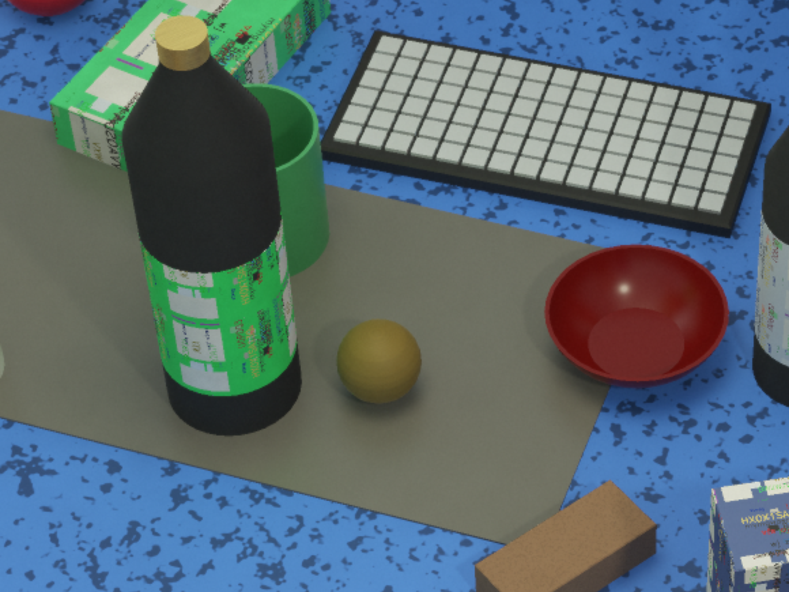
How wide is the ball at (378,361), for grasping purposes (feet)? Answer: about 0.2 feet
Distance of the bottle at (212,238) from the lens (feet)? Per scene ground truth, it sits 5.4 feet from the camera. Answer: 5.4 feet
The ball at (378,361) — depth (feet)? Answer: about 5.8 feet
